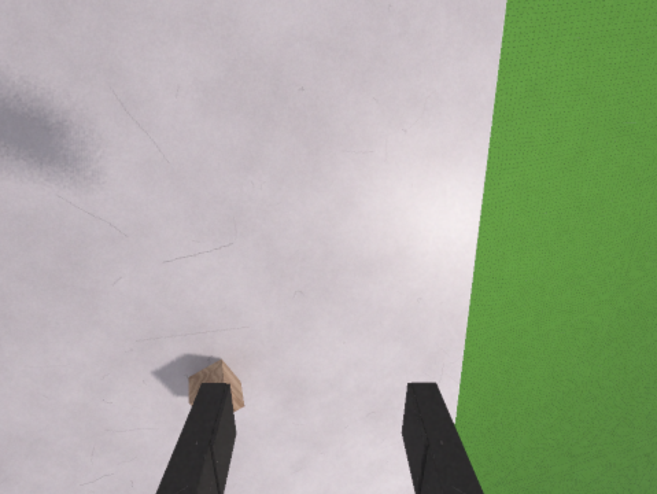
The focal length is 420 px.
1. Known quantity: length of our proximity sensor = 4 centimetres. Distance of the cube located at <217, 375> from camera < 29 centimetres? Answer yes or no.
yes
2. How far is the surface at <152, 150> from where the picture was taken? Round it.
The surface at <152, 150> sits about 19 centimetres away.
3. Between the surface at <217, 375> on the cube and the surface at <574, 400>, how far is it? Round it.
I get 201 centimetres.
